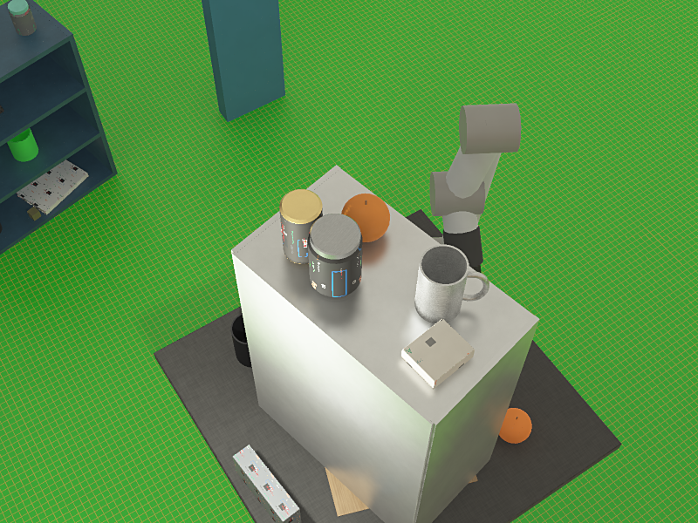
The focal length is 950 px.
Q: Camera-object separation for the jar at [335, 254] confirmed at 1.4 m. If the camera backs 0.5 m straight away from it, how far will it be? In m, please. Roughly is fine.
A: 1.9 m
